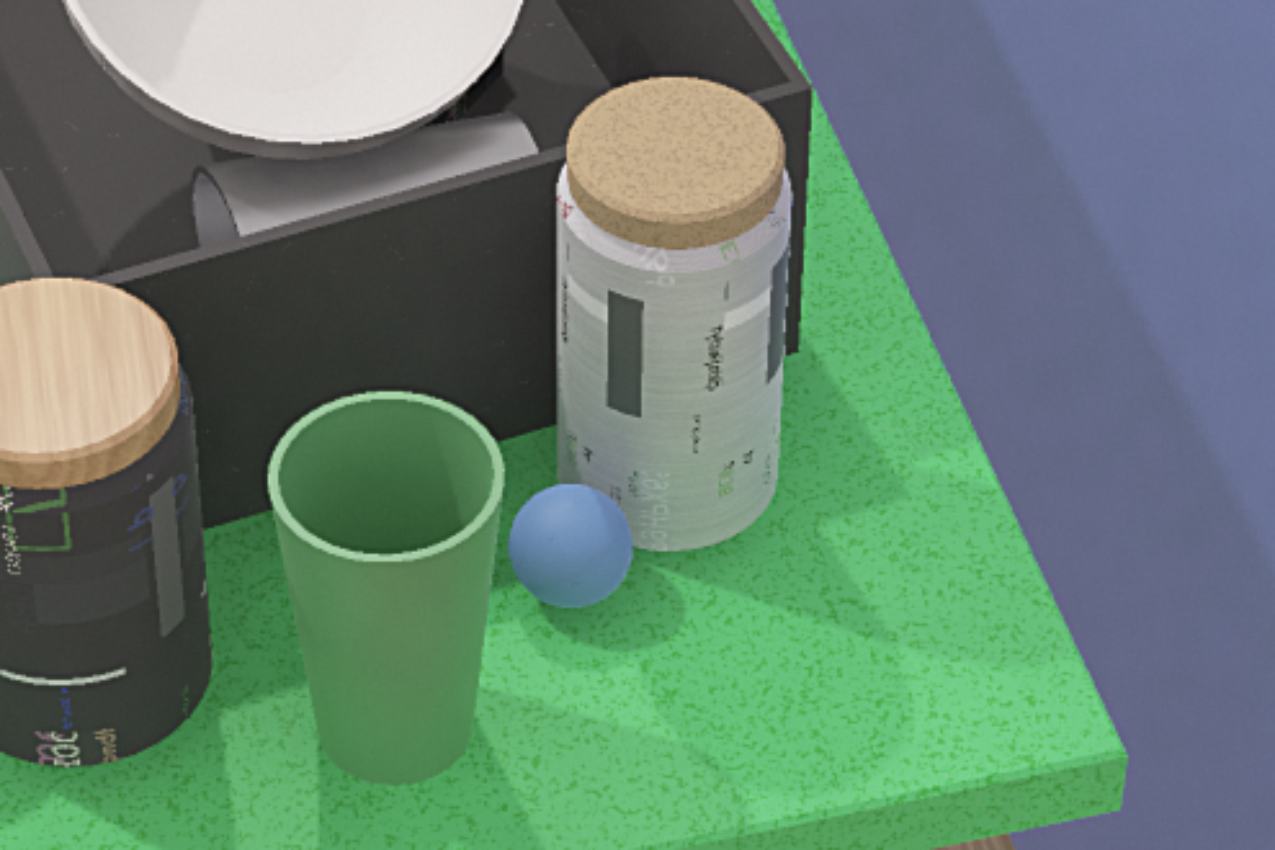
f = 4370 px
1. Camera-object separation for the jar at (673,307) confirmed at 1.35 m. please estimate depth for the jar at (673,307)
1.35 m
